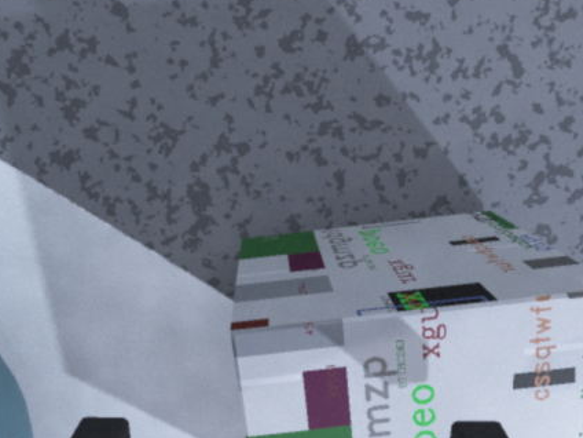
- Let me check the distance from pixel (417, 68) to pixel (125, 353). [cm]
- Roughly 14.4cm in a straight line.
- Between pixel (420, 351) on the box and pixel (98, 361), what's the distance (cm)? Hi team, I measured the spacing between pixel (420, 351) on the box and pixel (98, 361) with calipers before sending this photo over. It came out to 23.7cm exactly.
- From what you told me, 23.7cm.
